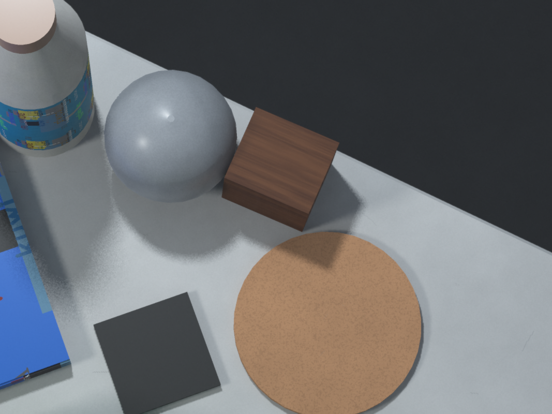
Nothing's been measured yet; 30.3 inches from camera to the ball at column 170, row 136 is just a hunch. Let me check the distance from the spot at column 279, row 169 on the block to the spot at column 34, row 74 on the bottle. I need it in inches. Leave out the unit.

5.6

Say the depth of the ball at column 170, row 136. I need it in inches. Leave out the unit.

35.1

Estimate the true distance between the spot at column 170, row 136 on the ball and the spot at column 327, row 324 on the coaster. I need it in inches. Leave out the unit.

5.1

